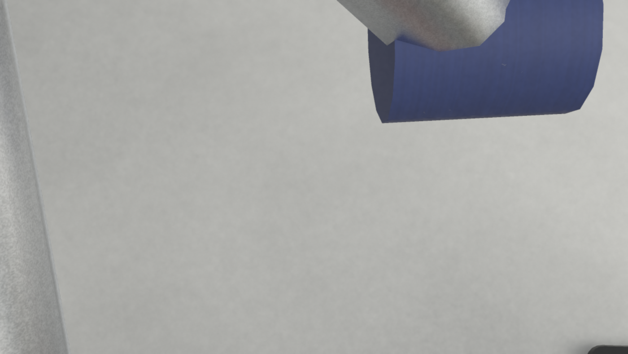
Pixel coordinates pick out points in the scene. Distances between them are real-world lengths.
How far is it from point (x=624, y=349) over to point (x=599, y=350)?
1.3 centimetres
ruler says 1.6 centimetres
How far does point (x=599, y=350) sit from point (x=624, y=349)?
1.6 centimetres
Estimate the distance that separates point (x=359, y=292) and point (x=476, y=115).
25.9 centimetres
